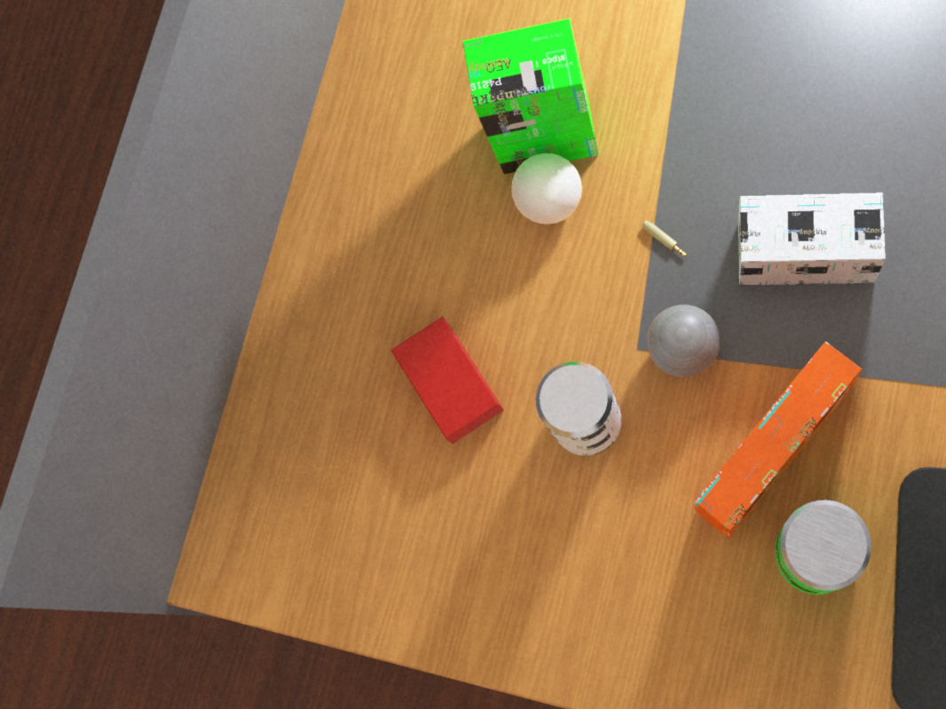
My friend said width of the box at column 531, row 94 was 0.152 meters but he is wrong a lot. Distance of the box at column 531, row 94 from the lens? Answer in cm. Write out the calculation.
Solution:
Actual size ≈ 9.6 cm
Edges: (475, 109), (584, 86)
Size in the image = √((584 − 475)² + (109 − 86)²) = 111 px
Focal length ≈ 1330 px
Depth = focal length × actual size / size in the image = 1330 × 9.6 / 111 = 115.0 cm
